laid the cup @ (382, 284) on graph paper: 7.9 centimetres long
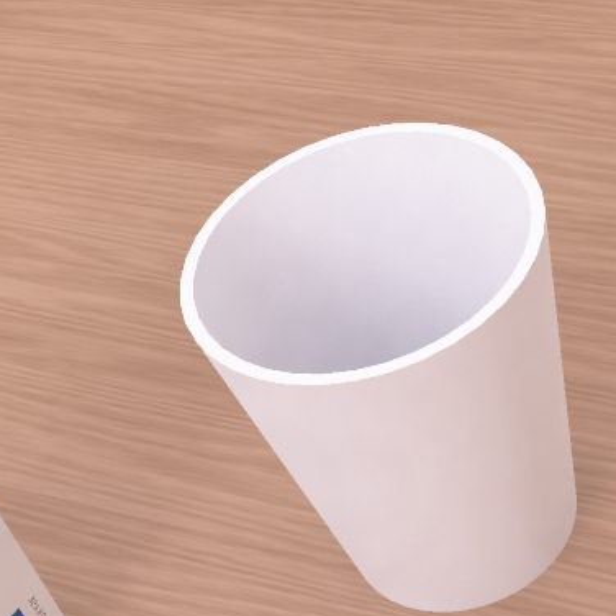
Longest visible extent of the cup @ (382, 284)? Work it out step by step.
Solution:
Physical size ~ 7.9 cm (from the question)
There's nothing to calculate: the length is 7.9 cm.
